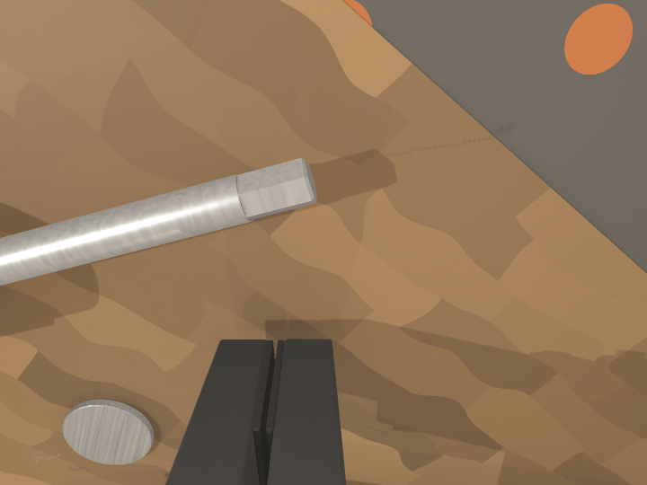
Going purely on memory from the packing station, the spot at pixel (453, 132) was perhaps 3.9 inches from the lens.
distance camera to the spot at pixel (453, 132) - 3 inches.
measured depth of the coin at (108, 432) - 4.2 inches.
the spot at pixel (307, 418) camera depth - 2.8 inches.
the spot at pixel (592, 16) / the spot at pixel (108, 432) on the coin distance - 4.9 inches.
